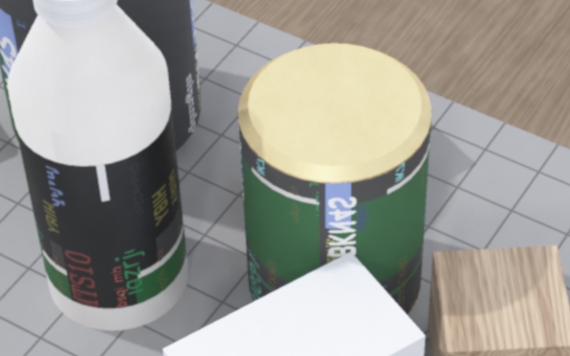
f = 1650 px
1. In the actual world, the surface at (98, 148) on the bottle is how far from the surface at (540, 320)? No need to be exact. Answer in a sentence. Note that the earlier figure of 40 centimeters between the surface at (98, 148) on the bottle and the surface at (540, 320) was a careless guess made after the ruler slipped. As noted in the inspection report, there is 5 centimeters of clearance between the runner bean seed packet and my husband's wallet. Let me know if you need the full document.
The 3D distance between the surface at (98, 148) on the bottle and the surface at (540, 320) comes to 18 centimeters.
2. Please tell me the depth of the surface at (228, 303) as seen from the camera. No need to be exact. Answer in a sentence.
The distance from the camera to the surface at (228, 303) is 70 centimeters.
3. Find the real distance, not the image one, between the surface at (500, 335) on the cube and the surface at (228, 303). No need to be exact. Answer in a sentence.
Measured in 3D, the distance from the surface at (500, 335) on the cube to the surface at (228, 303) is 13 centimeters.
